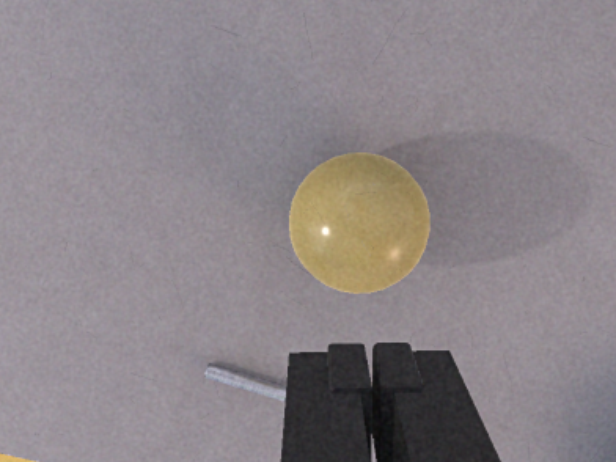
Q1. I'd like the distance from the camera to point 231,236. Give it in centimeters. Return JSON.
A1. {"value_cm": 29.2}

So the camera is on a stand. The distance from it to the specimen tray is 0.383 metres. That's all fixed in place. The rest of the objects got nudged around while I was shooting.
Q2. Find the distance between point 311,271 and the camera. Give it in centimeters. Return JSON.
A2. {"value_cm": 25.3}

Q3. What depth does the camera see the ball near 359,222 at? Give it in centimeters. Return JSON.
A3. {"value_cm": 23.3}

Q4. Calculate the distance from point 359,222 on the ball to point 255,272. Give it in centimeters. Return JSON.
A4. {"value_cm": 8}

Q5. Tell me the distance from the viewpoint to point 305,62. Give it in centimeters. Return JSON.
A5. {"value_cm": 27.1}

